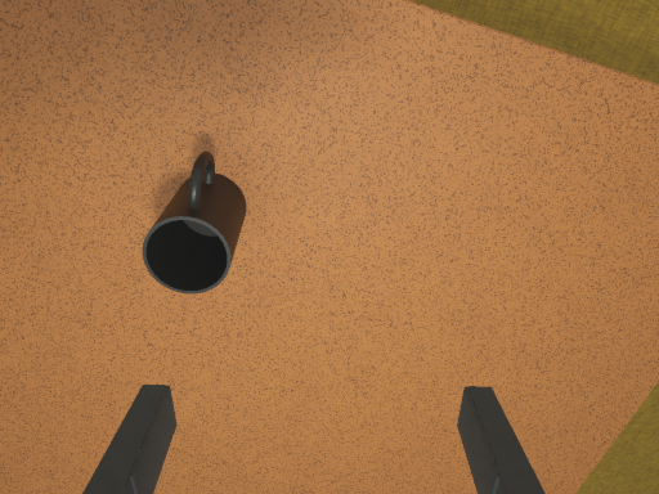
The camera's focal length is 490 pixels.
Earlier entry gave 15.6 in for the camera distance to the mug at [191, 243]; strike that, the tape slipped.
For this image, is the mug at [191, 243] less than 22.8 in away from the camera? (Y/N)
Y
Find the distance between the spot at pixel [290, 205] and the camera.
19.9 in
